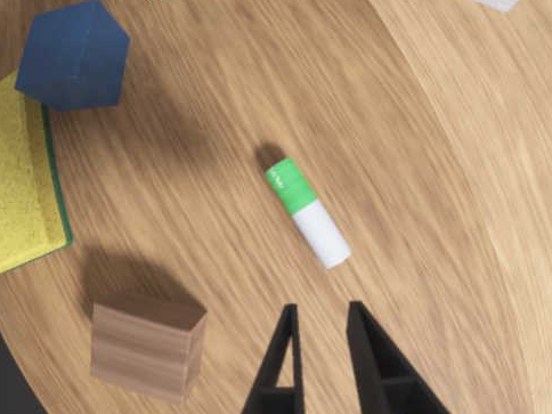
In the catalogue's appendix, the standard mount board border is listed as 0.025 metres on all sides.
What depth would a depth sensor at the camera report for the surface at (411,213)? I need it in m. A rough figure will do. 0.15 metres
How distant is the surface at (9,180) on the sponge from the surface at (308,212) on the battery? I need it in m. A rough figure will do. 0.15 metres
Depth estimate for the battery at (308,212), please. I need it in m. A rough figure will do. 0.14 metres
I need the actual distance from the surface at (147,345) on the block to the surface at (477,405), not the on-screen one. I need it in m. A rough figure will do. 0.18 metres
